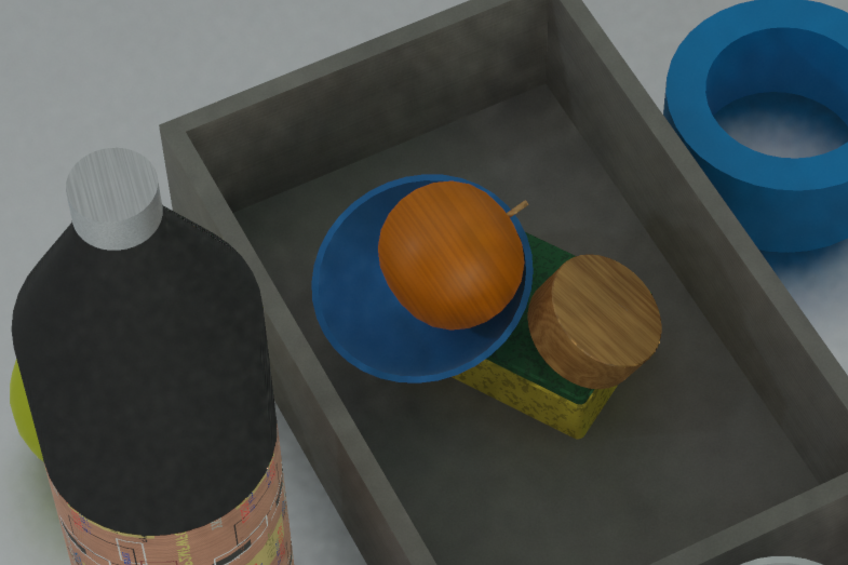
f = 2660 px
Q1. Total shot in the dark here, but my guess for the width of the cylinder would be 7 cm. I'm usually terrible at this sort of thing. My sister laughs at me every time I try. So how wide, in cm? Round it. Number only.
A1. 5

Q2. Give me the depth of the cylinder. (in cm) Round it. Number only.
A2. 112

